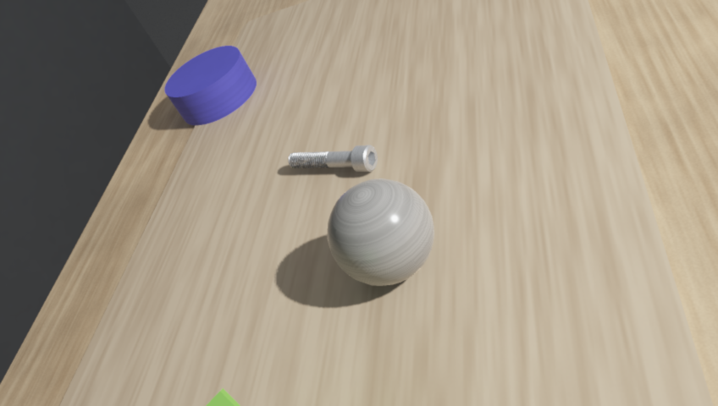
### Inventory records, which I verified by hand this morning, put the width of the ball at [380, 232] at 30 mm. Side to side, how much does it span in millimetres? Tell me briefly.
For the ball at [380, 232], the width is 30 millimeters.

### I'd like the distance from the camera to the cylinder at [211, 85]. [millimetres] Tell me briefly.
The range from the camera to the cylinder at [211, 85] is 303 millimeters.

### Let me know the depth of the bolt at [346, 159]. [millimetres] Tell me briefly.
In camera coordinates, the bolt at [346, 159] has a depth of 236 millimeters.

